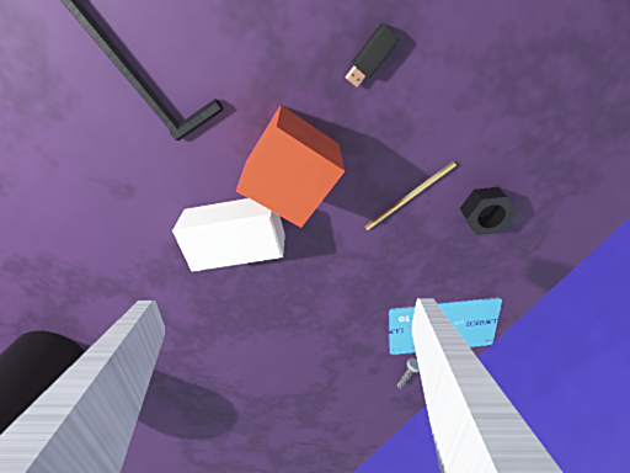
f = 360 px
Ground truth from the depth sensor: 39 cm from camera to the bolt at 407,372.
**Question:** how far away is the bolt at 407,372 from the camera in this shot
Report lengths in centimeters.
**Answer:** 39 cm

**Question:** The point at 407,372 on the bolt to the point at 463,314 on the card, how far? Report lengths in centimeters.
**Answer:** 9 cm

